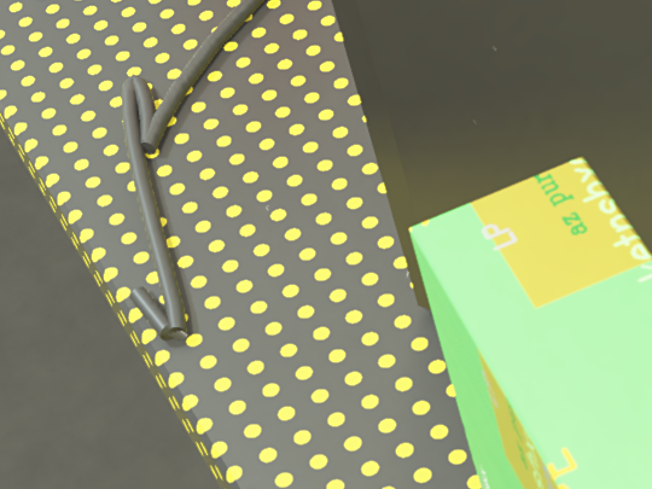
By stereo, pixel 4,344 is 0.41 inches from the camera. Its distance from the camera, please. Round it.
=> That 0.41 inches doesn't fit this picture. I'd estimate 75 inches.
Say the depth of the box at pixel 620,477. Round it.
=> 15 inches, roughly.
